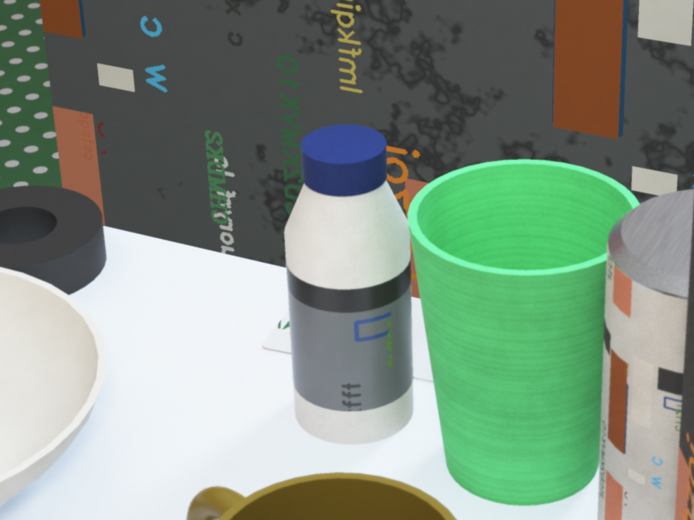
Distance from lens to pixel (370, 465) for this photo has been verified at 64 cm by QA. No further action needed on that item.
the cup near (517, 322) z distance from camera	58 cm
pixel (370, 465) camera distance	64 cm
